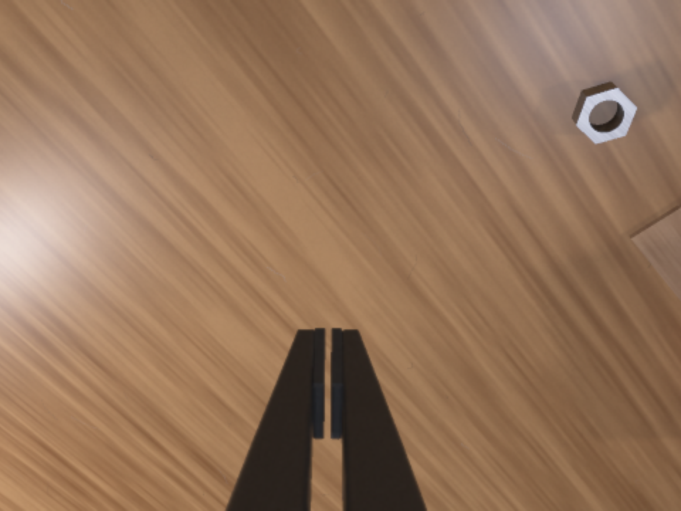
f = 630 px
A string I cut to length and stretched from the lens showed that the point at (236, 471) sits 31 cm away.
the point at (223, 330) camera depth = 26.8 cm
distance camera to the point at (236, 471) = 31 cm
